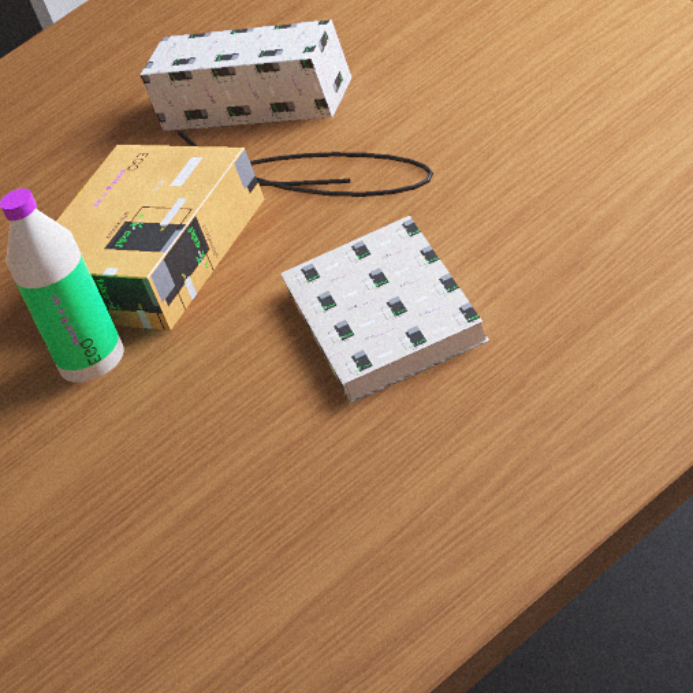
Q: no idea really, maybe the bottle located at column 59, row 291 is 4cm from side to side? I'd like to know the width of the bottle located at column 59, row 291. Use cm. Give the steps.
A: Depth ≈ 200.3 cm
Opposite edges: (25, 298), (86, 269)
Size in pixels = √((86 - 25)² + (298 - 269)²) = 68 px
Focal length ≈ 2190 px
True size = depth × size in pixels / focal length = 200.3 × 68 / 2190 = 6.2 cm
